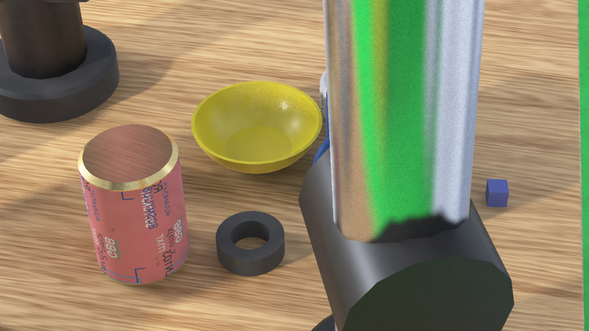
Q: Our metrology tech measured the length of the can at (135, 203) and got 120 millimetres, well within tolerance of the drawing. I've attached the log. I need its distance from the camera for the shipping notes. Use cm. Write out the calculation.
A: True size = 12.0 cm (your figure)
Edges: (121, 126), (152, 282)
Size in pixels = √((152 - 121)² + (282 - 126)²) = 159 px
Focal length ≈ 980 px
Depth = focal length × true size / size in pixels = 980 × 12.0 / 159 = 74.0 cm
